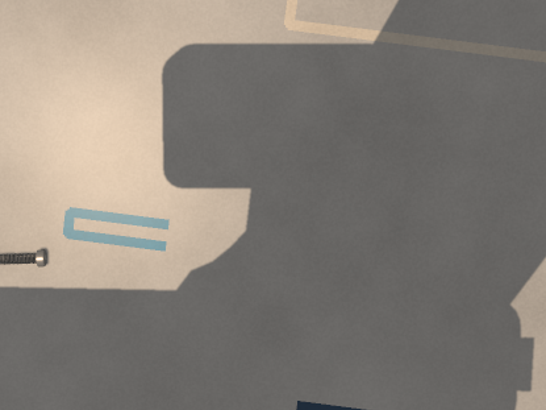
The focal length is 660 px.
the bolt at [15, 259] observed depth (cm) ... 17
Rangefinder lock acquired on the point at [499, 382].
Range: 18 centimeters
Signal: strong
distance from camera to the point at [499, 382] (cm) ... 18
